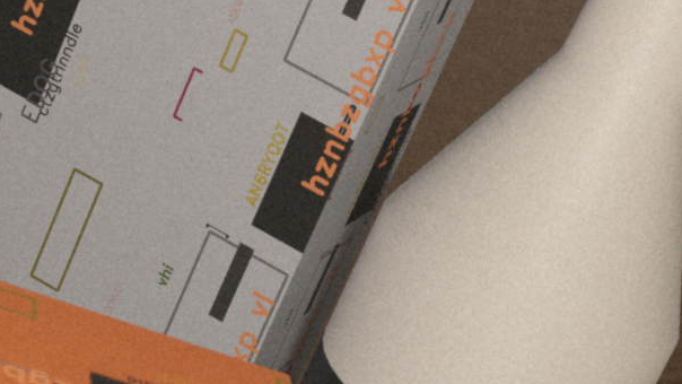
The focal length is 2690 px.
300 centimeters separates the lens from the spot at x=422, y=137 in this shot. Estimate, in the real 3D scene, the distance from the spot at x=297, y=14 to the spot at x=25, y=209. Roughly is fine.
Straight line: 7 centimeters.
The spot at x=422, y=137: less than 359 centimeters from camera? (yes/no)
yes
